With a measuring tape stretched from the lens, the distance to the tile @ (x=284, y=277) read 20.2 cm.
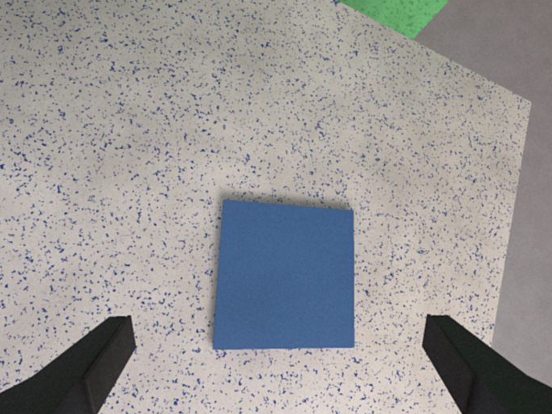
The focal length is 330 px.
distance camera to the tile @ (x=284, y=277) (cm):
20.2
